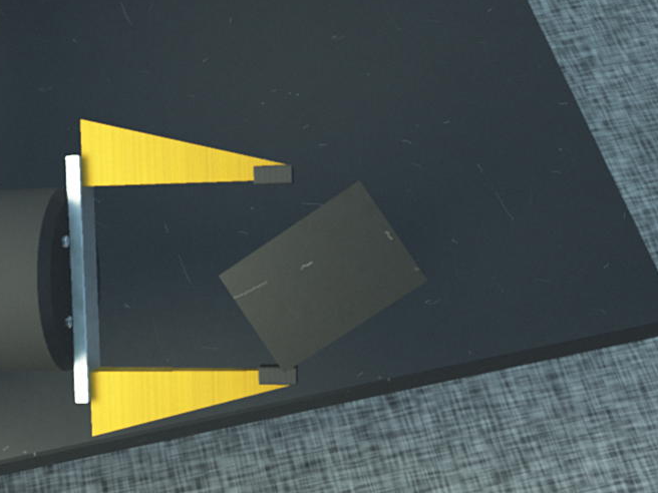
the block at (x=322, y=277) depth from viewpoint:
36 cm.
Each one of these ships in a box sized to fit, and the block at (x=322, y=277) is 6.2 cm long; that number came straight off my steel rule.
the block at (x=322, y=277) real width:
4.3 cm.
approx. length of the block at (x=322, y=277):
6.2 cm.
